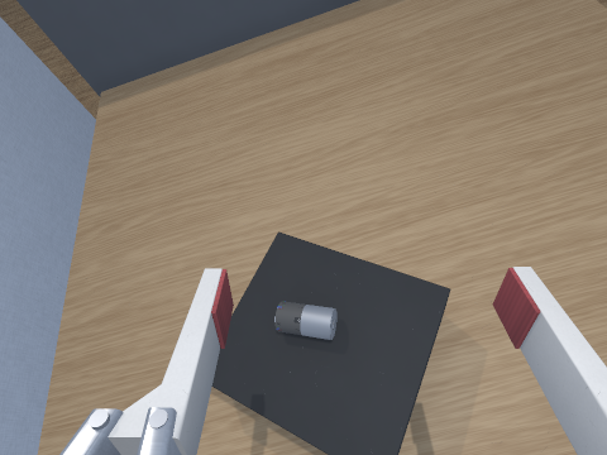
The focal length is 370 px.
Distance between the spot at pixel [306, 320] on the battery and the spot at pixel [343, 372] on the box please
6.5 cm
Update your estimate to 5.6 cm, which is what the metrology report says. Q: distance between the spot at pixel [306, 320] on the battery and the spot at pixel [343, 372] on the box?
5.6 cm
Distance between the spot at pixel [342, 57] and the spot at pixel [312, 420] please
60.6 cm
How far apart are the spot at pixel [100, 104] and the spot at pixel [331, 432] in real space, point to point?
79.8 cm
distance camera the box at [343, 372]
32.8 cm
